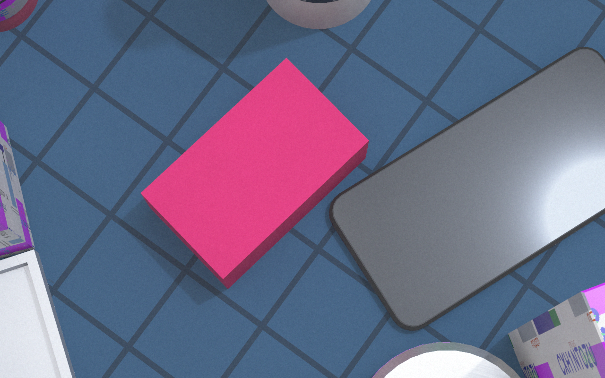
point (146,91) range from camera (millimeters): 666
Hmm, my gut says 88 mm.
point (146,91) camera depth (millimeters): 666
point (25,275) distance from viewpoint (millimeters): 646
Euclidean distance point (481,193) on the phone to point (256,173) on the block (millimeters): 110
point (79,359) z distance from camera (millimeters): 641
